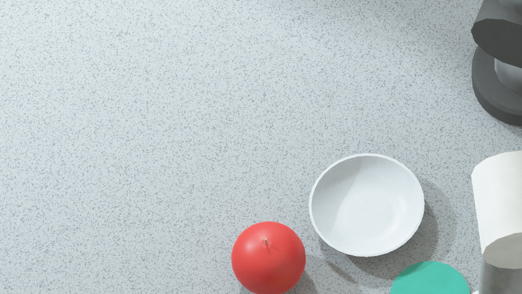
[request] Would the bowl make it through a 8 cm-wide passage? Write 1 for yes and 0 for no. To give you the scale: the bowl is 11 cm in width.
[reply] 0
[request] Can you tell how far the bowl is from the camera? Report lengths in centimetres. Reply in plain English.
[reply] 288 cm from the camera.
